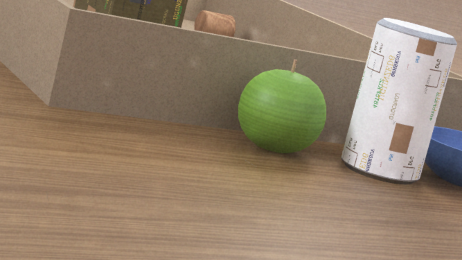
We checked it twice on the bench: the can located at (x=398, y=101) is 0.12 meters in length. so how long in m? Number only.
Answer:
0.12
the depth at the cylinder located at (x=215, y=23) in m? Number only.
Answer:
1.291
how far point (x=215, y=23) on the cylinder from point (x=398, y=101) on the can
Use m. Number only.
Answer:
0.522
